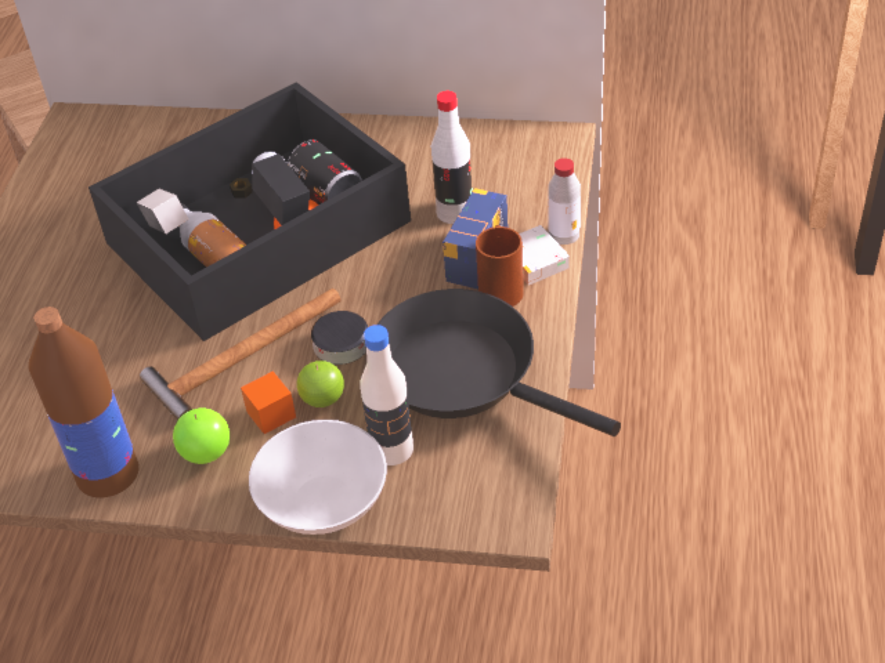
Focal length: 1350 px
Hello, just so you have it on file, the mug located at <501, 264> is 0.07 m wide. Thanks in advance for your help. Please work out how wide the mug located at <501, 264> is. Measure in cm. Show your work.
Actual size = 7.0 cm (from the question)
So the width is 7.0 cm.
